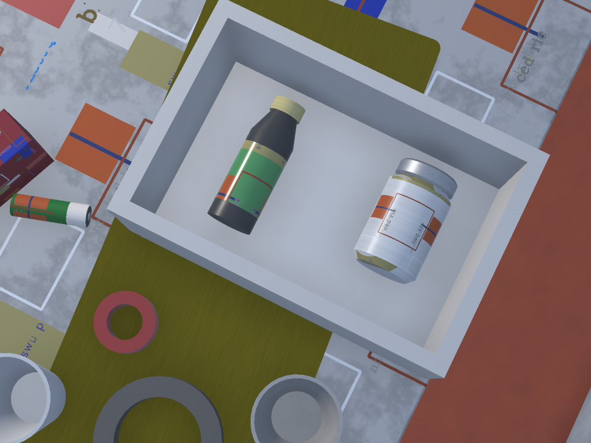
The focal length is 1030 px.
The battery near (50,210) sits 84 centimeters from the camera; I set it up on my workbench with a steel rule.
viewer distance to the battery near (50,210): 84 centimeters
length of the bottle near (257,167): 11.4 centimeters
